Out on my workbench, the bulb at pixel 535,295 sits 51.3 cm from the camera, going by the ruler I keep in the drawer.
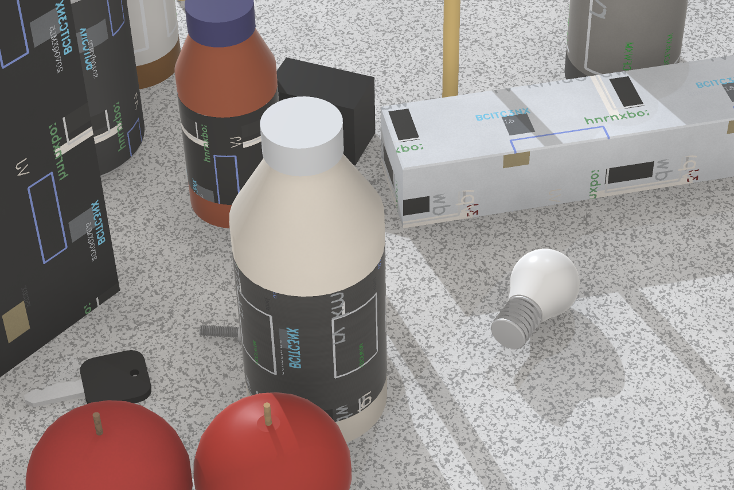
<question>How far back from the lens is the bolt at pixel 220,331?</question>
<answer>52.3 cm</answer>
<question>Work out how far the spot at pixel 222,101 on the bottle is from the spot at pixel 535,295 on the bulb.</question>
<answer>11.8 cm</answer>
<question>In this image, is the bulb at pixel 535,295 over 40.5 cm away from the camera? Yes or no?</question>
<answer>yes</answer>
